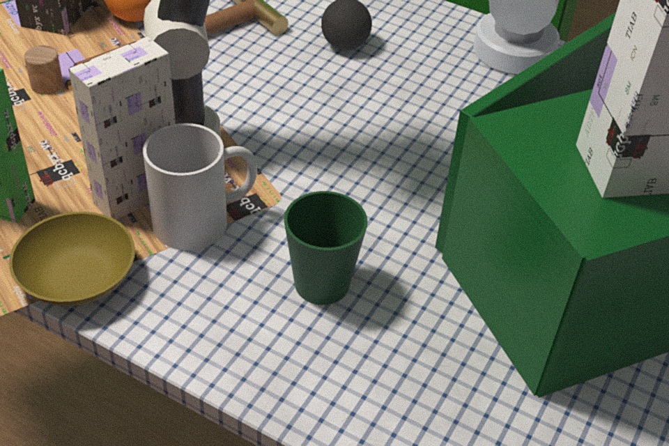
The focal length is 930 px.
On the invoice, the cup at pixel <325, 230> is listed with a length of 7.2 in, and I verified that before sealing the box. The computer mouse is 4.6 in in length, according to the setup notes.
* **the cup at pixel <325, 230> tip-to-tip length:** 7.2 in.
